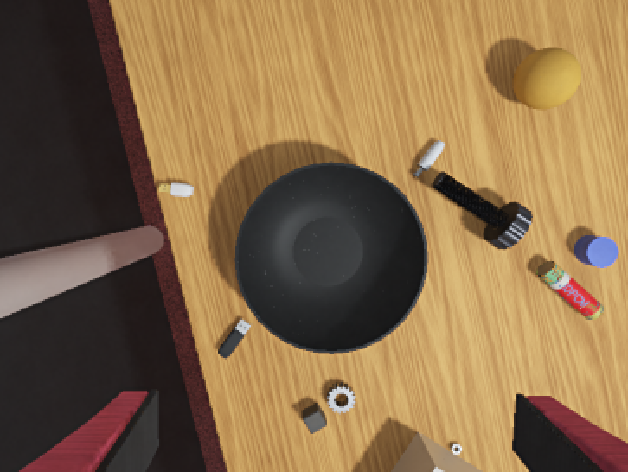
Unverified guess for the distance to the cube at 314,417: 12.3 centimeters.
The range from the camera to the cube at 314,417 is 43.3 centimeters.
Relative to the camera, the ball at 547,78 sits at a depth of 37.2 centimeters.
